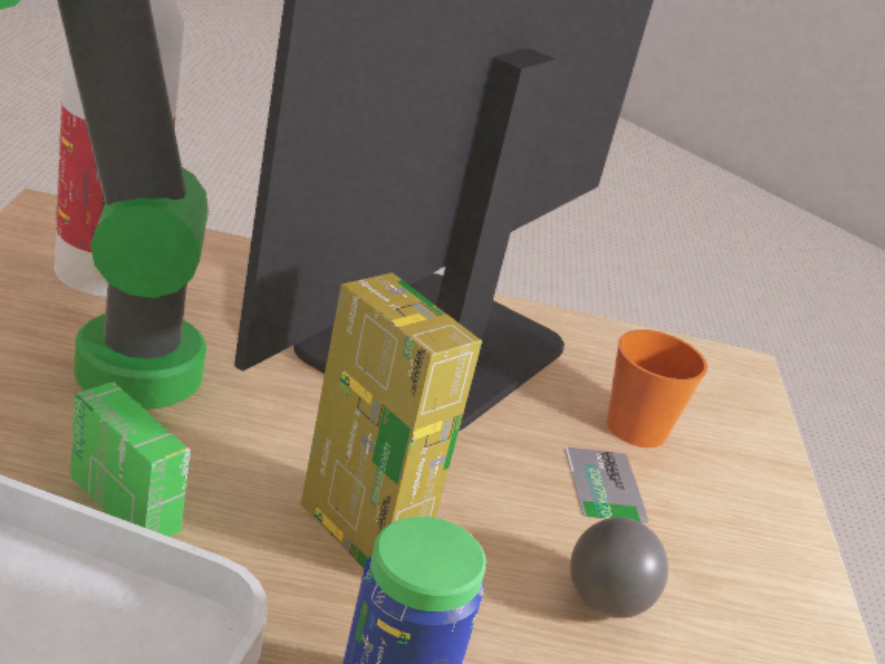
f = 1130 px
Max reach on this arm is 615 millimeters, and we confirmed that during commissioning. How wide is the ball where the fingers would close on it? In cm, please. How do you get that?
Distance from the camera ≈ 74.3 cm
Edge pixels: (570, 568), (667, 568)
Size in pixels = 667 − 570 = 97 px
Actual size = distance from the camera × size in pixels ÷ focal length = 74.3 × 97 ÷ 1130 = 6.4 cm
